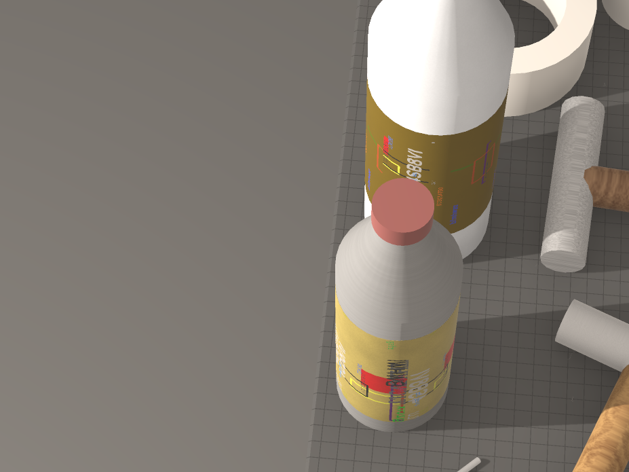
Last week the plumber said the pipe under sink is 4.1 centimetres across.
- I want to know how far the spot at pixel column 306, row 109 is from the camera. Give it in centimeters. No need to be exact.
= 202
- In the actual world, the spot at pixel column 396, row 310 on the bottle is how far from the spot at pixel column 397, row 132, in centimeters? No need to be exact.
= 11
